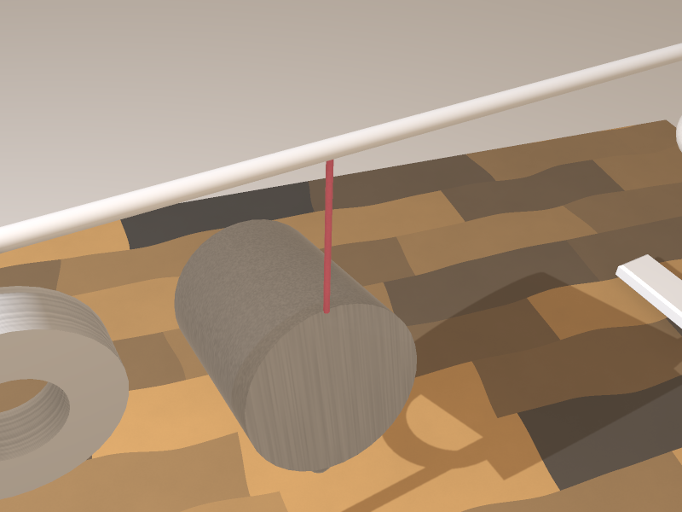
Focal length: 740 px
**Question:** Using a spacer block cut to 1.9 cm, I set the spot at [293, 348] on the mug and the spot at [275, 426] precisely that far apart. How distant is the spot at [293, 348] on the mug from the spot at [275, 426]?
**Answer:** The stated value is 1.9 cm.

